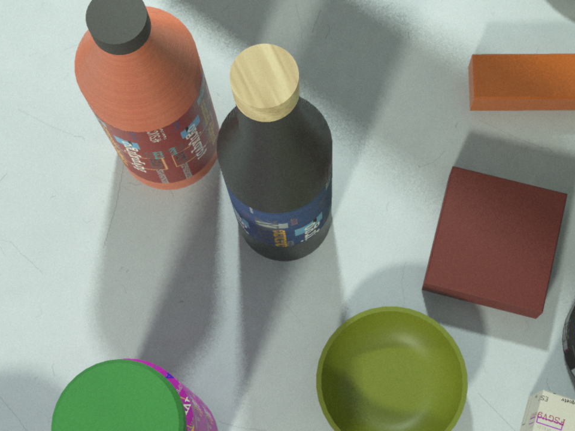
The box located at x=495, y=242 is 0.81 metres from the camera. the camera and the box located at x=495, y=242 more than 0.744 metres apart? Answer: yes
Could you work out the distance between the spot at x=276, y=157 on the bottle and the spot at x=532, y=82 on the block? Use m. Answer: 0.295
